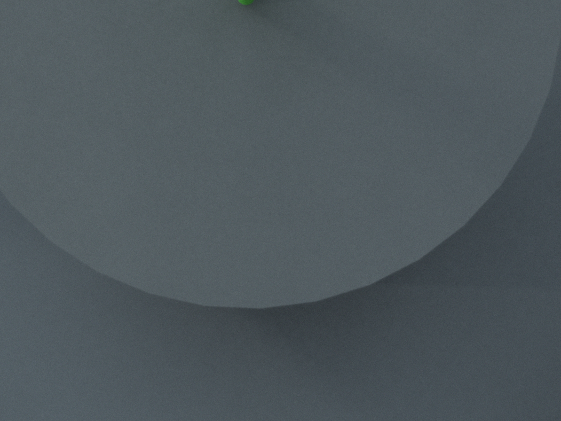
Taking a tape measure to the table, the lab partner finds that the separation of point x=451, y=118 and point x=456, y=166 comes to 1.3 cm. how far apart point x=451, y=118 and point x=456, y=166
Based on your figure, 1.3 cm.
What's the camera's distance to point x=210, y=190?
The depth is 39.7 cm.
